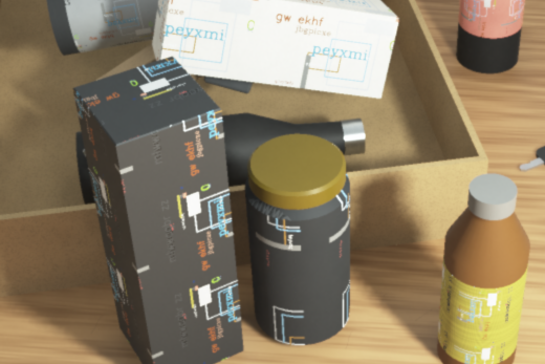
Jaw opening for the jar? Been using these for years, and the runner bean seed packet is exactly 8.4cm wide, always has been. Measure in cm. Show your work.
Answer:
Distance ≈ 74.3 cm
Edges: (249, 239), (349, 239)
Span in the image = 349 − 249 = 100 px
Focal length ≈ 1110 px
True span = distance × span in the image / focal length = 74.3 × 100 / 1110 = 6.7 cm
